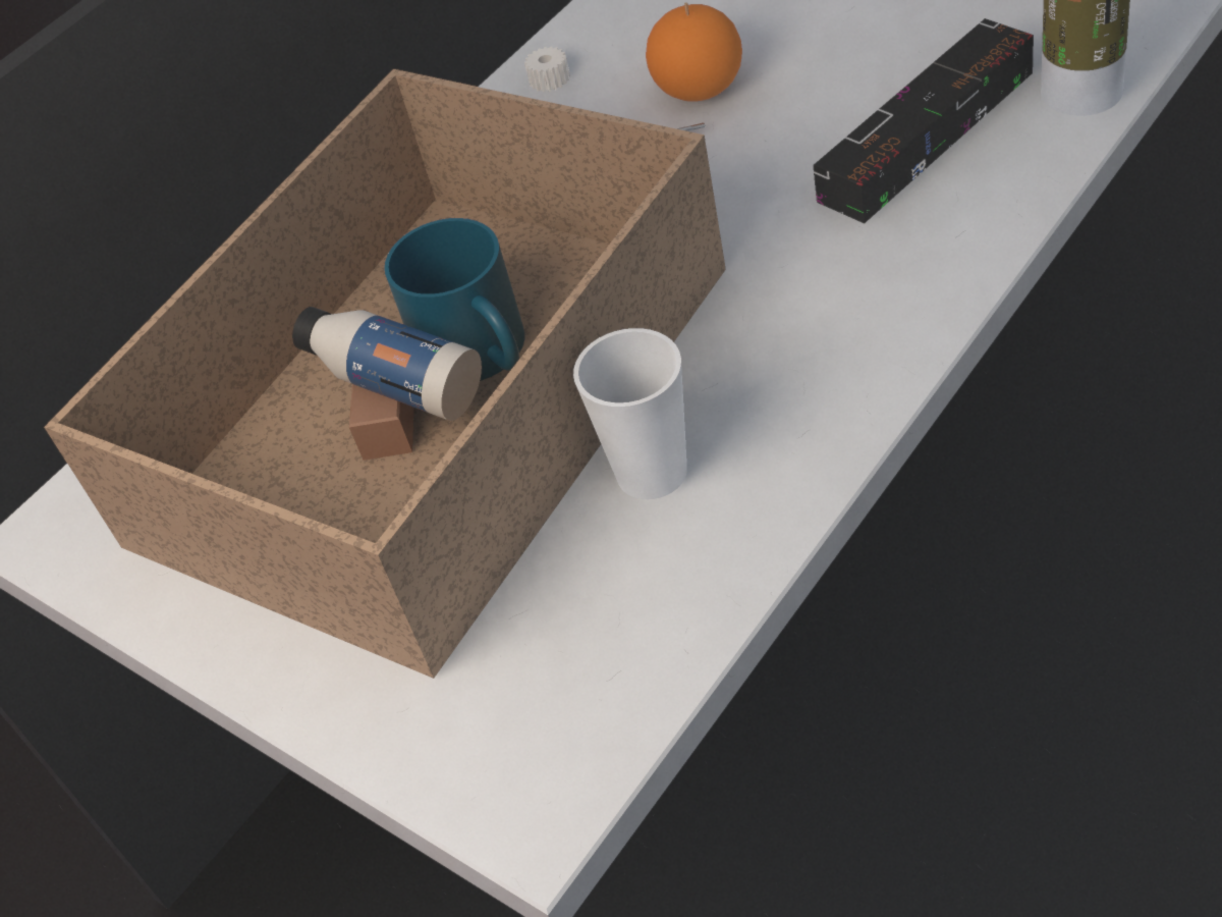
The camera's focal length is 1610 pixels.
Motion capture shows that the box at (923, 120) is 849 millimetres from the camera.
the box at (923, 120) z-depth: 849 millimetres
